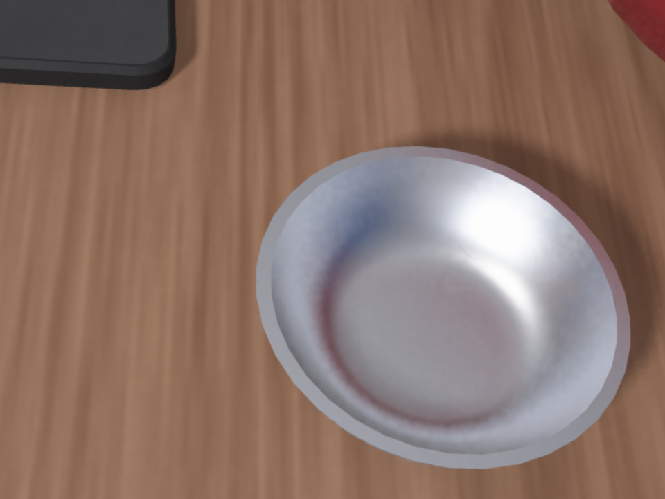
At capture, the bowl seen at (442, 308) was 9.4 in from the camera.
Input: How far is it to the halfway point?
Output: 4.7 in
